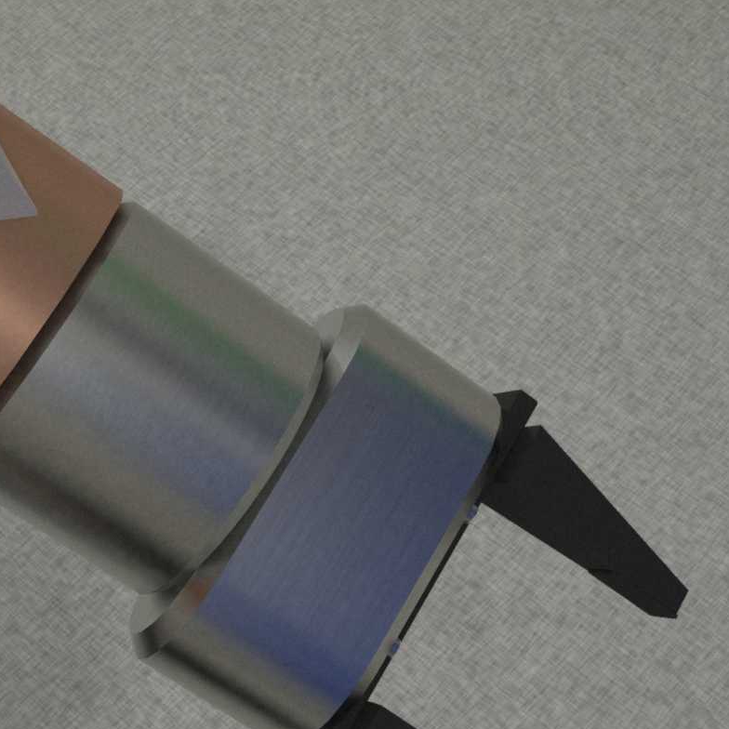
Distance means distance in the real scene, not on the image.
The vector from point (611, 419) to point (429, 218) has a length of 10 inches.
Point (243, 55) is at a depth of 59.5 inches.
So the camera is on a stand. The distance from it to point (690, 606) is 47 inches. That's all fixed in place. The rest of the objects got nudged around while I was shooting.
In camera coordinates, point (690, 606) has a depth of 47 inches.
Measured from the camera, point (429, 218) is 55.1 inches away.
